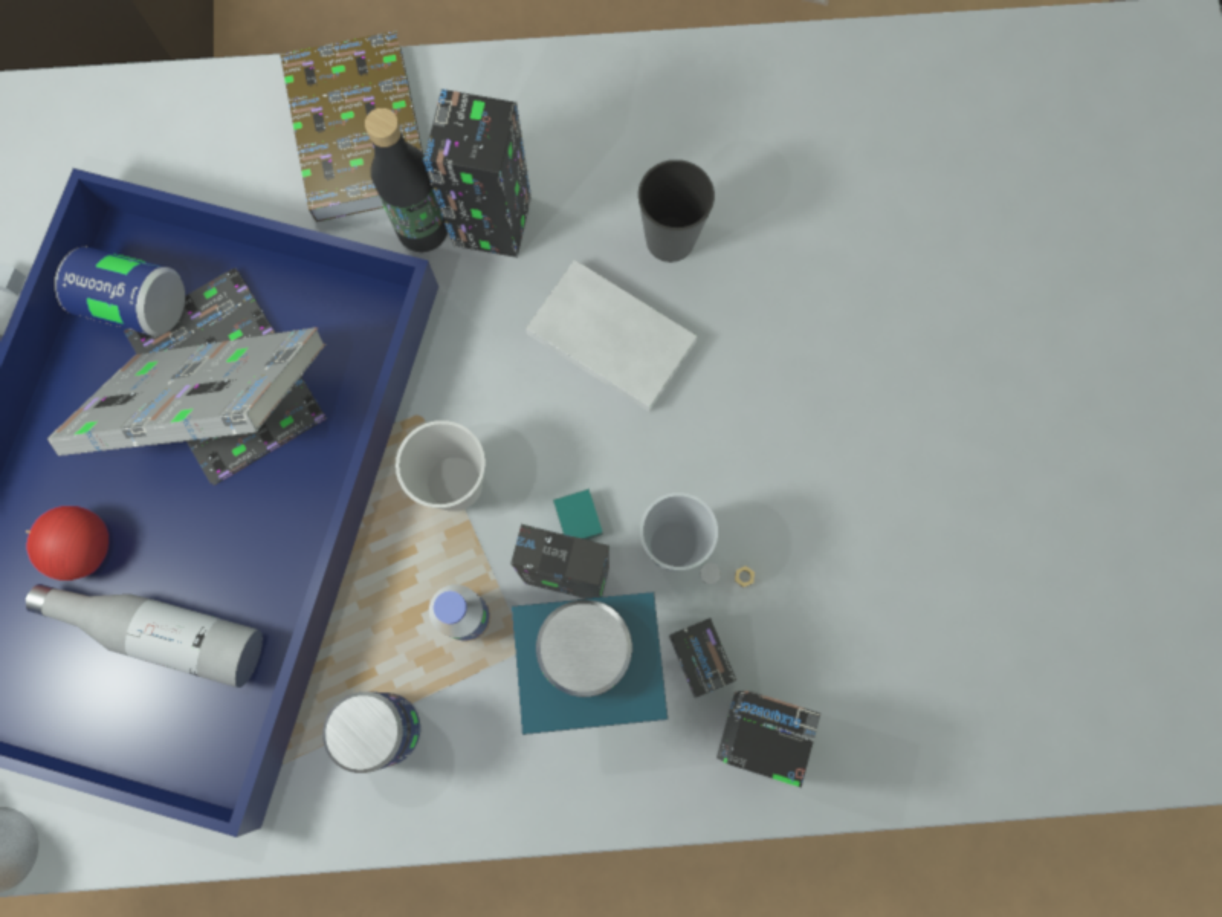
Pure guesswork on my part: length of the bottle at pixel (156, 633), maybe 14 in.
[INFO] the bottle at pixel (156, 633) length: 9.4 in.
